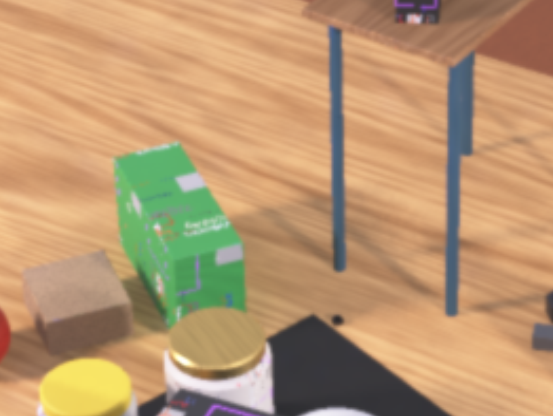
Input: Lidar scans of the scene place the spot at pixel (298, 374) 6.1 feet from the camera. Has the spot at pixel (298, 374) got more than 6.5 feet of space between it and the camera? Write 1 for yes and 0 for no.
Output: 0
